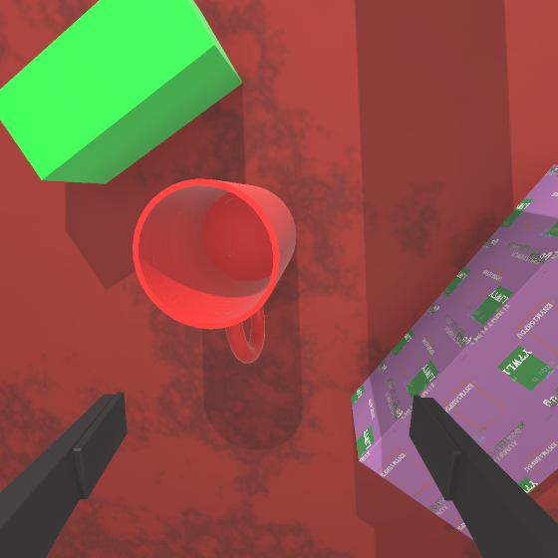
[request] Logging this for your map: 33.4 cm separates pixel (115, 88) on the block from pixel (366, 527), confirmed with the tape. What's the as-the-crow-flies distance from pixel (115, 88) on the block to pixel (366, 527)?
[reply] 33.4 cm.
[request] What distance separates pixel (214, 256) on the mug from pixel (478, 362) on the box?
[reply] 16.3 cm.
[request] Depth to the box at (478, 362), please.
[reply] 17.1 cm.
